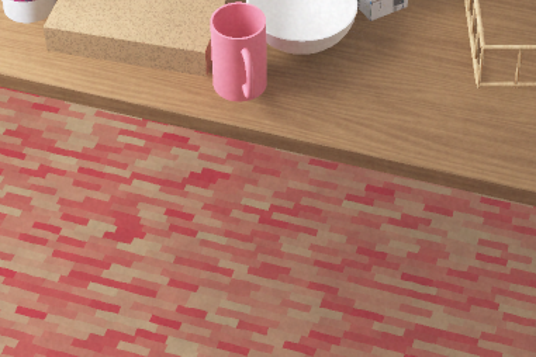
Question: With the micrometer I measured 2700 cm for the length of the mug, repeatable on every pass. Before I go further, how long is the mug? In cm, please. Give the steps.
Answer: 2700 cm can't be right, so I'll go by the picture.
Depth ≈ 187.2 cm
Endpoints: (237, 3), (240, 100)
Apparent size = √((240 - 237)² + (100 - 3)²) = 97 px
Focal length ≈ 1400 px
Physical size = depth · apparent size / focal length = 187.2 · 97 / 1400 = 13.0 cm
